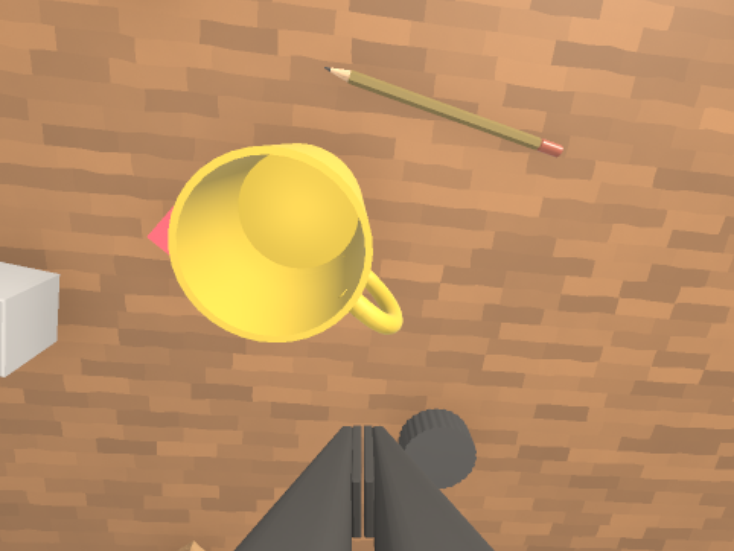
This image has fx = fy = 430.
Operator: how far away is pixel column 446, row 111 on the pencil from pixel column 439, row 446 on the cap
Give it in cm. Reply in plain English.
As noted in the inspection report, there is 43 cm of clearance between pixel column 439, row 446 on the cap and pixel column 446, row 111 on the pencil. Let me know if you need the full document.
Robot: It comes to 43 cm.
